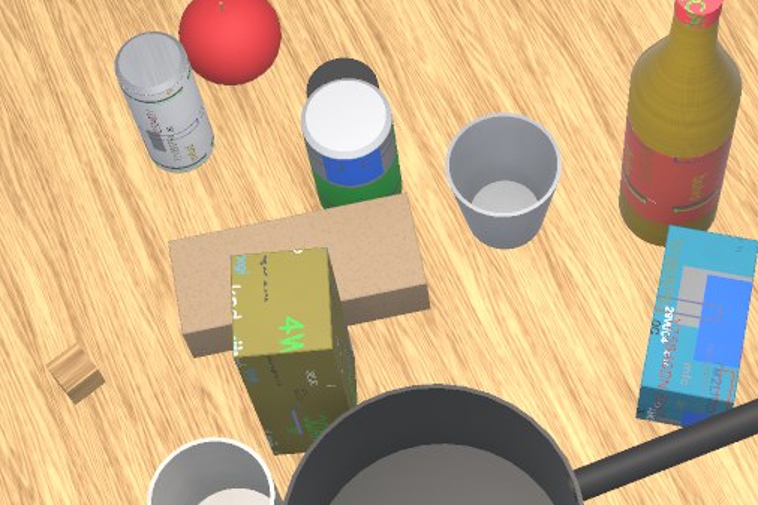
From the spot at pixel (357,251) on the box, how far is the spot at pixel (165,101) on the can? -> approx. 0.6 feet
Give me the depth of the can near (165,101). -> approx. 4.3 feet
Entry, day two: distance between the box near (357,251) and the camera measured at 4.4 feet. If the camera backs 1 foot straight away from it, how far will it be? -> 5.4 feet
